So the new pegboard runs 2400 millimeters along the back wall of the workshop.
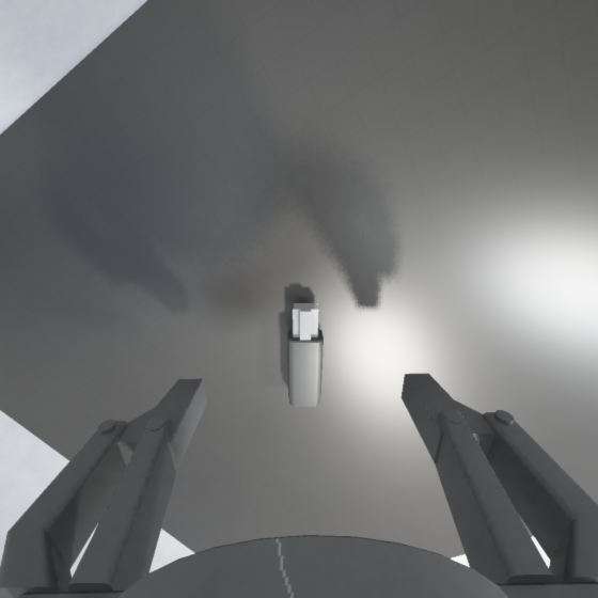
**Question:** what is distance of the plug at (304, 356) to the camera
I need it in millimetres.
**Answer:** around 127 millimeters

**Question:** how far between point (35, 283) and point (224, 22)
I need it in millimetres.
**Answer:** around 136 millimeters

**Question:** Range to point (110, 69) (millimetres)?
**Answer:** around 94 millimeters

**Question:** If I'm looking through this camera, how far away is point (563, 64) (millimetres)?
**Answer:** around 93 millimeters

